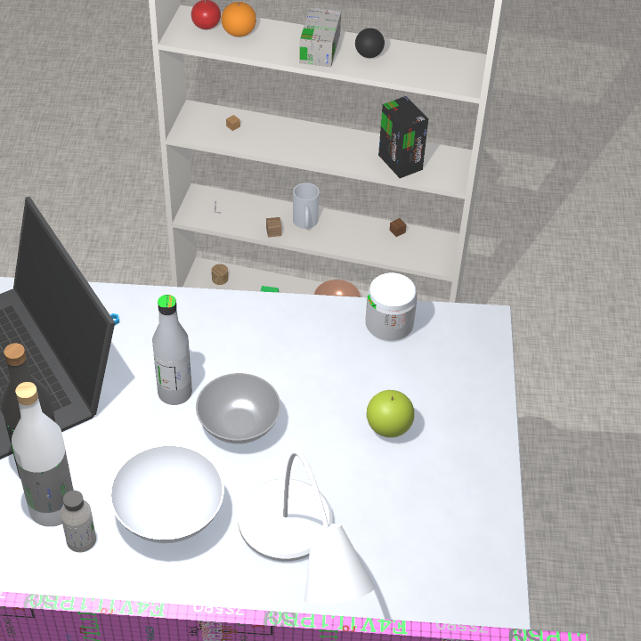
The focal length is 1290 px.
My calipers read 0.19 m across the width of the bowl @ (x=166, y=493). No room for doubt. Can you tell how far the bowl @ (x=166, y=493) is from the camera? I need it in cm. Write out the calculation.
Actual span ≈ 19.0 cm (from the question)
Opposite edges: (109, 493), (223, 493)
Span in pixels = 223 - 109 = 114 px
Distance from the camera = focal length × actual span / span in pixels = 1290 × 19.0 / 114 = 215.0 cm
